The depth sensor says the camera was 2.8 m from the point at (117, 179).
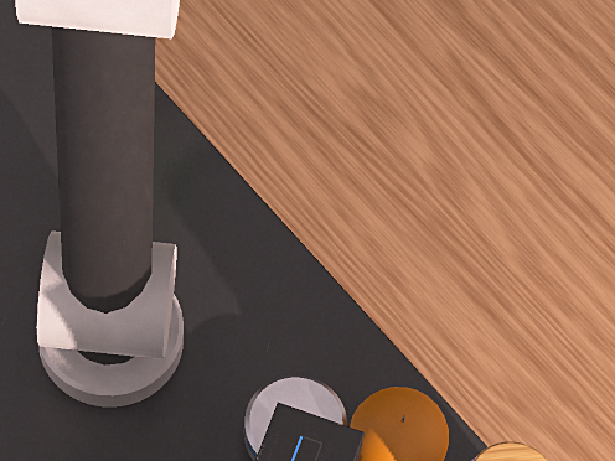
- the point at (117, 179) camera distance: 2.8 m
